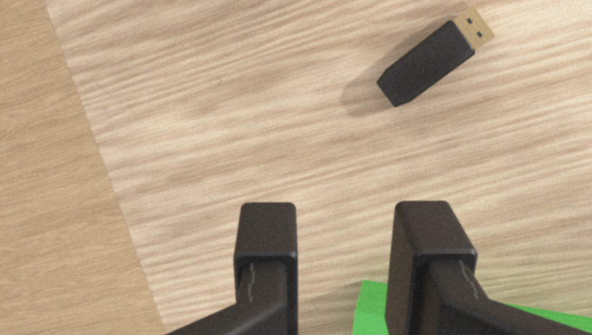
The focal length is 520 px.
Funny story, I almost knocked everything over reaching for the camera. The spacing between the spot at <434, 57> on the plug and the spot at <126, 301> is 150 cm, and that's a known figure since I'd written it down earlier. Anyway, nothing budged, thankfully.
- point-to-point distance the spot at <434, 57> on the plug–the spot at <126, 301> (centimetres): 150
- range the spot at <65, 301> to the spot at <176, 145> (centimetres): 152.7
